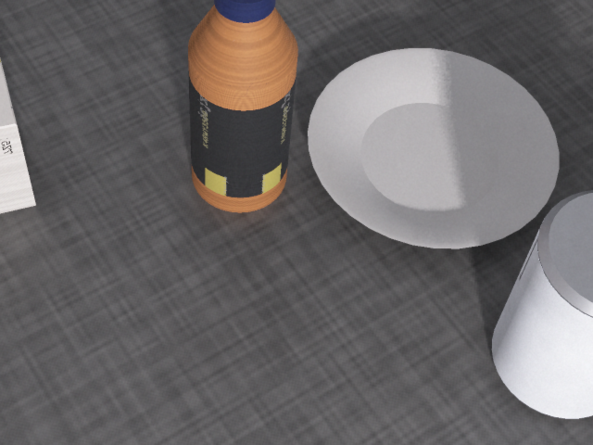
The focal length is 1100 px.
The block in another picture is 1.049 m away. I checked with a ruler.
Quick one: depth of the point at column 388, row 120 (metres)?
In camera coordinates, the point at column 388, row 120 has a depth of 0.674 m.
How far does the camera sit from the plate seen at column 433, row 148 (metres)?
The plate seen at column 433, row 148 is at a depth of 0.664 m.
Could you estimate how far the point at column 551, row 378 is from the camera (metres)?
Along the camera's viewing axis, the point at column 551, row 378 is 0.541 m out.
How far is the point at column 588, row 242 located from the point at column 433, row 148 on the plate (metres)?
From the point at column 433, row 148 on the plate to the point at column 588, row 242 it is 0.176 m.
